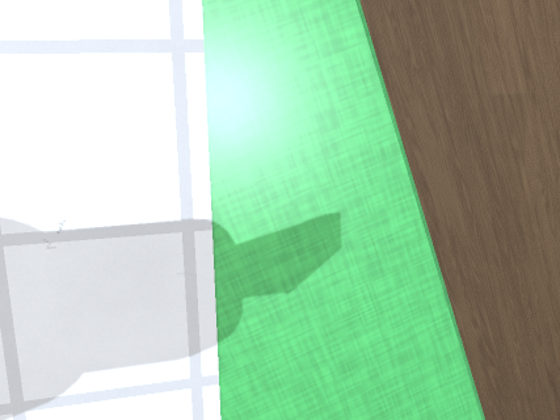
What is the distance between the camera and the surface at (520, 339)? roughly 52.3 in
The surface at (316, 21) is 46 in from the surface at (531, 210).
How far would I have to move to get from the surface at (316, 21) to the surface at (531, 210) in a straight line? 46 in
